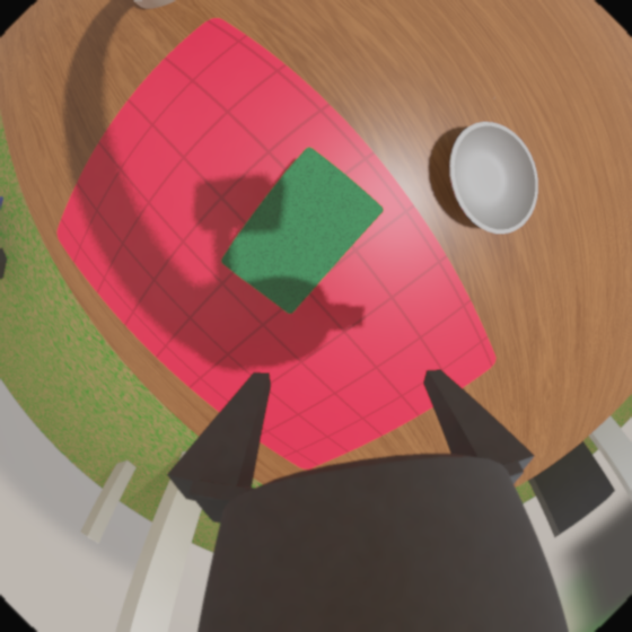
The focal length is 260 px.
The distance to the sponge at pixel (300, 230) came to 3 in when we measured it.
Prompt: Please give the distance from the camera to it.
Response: 3 in

